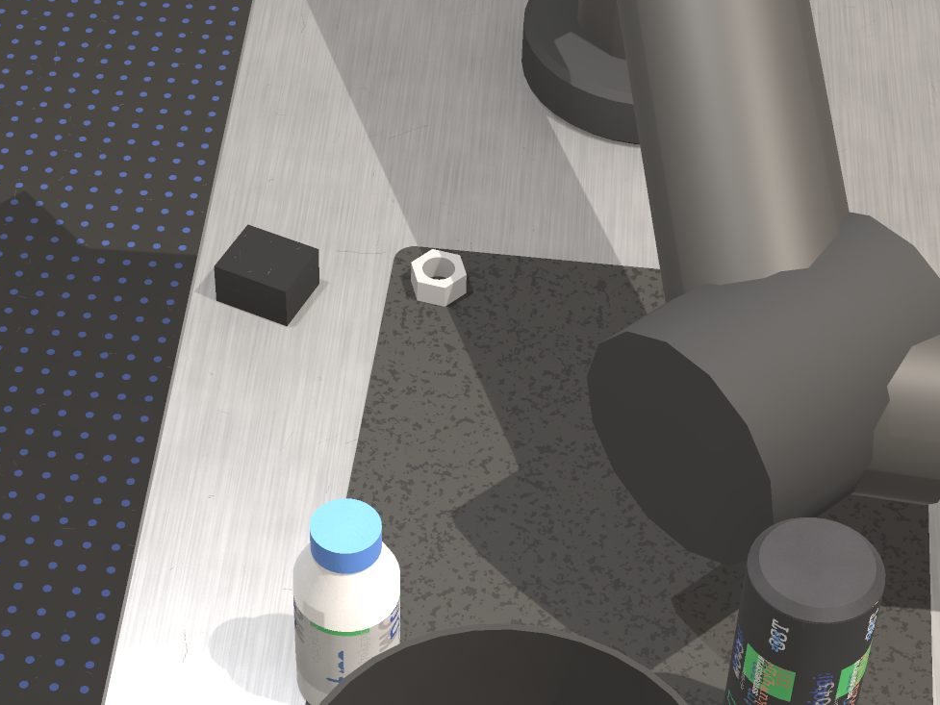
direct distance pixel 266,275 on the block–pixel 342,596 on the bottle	26 cm
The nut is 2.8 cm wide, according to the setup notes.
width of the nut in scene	2.8 cm
